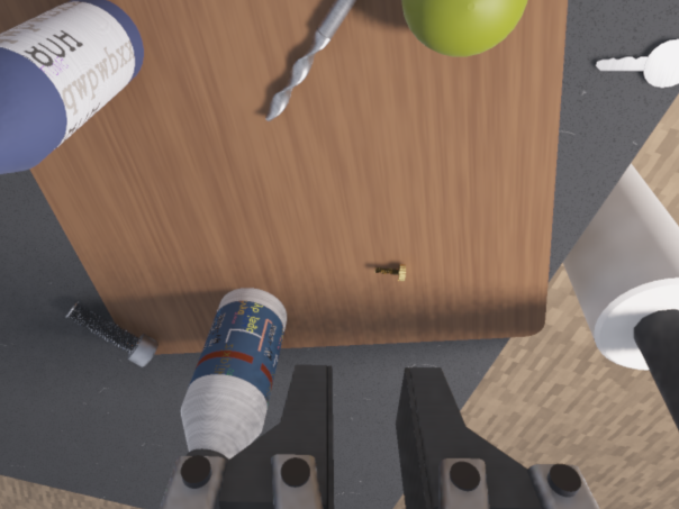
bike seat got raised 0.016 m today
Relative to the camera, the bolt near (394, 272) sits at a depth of 0.39 m.
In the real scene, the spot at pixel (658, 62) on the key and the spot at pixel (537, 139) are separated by 0.07 m, point to point.
